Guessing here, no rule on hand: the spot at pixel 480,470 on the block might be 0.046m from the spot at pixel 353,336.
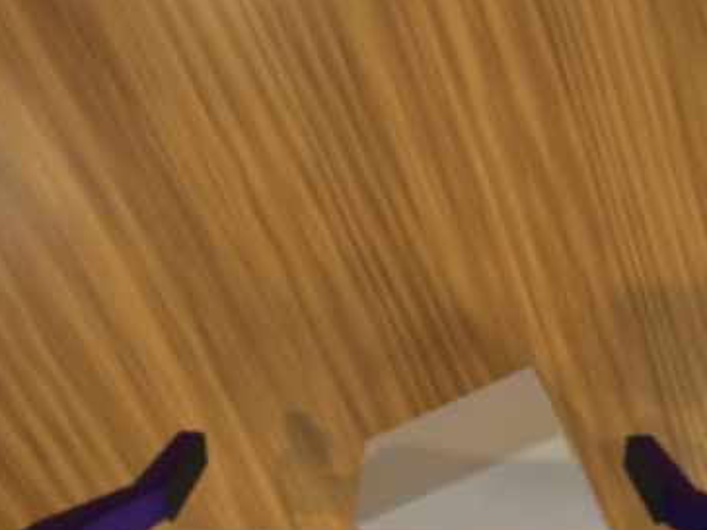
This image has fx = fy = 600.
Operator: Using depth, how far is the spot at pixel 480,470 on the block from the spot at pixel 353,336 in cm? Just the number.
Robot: 6.3
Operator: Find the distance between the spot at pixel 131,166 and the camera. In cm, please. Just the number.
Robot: 19.6
